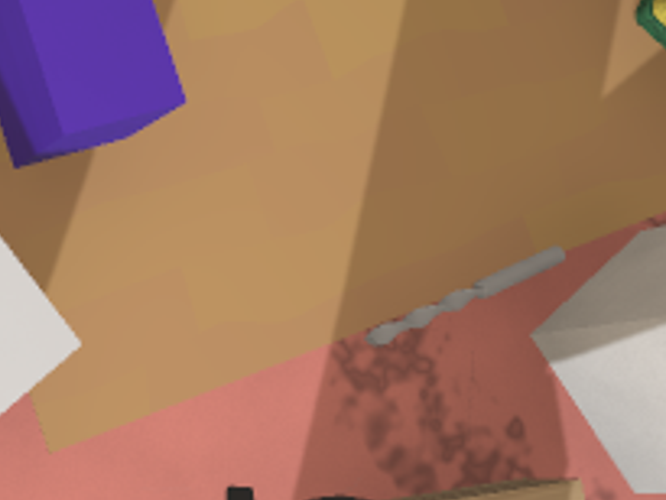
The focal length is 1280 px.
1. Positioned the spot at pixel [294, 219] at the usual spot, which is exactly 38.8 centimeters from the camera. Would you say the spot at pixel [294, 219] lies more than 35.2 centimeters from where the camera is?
Yes
